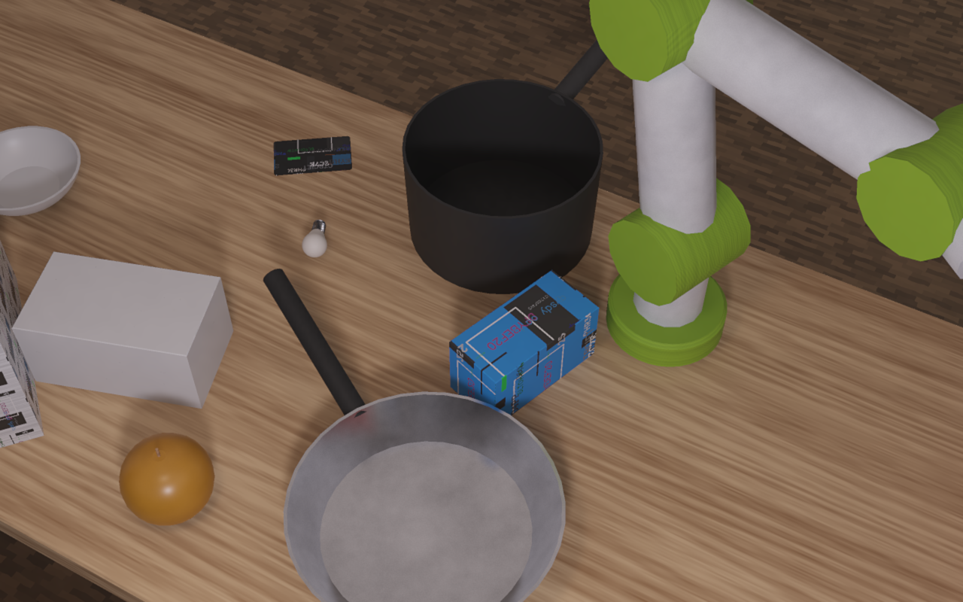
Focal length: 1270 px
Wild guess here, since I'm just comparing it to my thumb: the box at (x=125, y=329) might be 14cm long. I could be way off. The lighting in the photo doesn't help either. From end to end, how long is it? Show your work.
Distance from the camera ~ 119.8 cm
Edge pixels: (21, 311), (226, 345)
Size in pixels = sqrt((226 - 21)**2 + (345 - 311)**2) = 208 px
Real size = distance from the camera * size in pixels / focal length = 119.8 * 208 / 1270 = 19.6 cm
